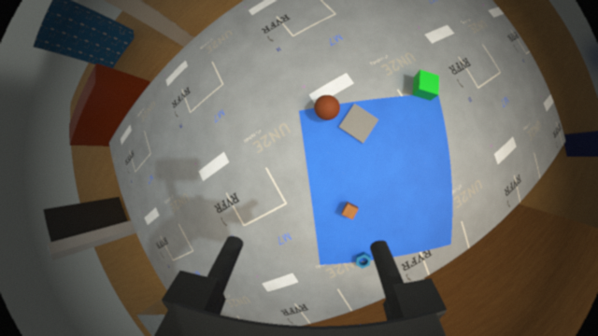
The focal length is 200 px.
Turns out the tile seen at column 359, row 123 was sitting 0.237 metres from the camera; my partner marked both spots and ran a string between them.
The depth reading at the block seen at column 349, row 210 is 0.233 metres.
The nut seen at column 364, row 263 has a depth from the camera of 0.24 metres.
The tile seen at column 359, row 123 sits 0.237 metres from the camera.
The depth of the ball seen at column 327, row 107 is 0.218 metres.
